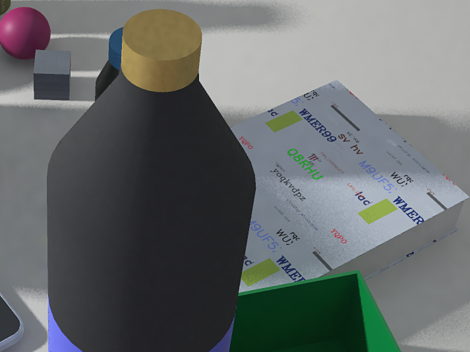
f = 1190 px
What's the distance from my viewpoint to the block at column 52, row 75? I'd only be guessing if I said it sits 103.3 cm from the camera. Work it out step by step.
Physical span: about 2.6 cm
Opposite edges: (33, 75), (70, 75)
Apparent span = 70 - 33 = 37 px
Depth = focal length * physical span / apparent span = 1190 * 2.6 / 37 = 83.6 cm
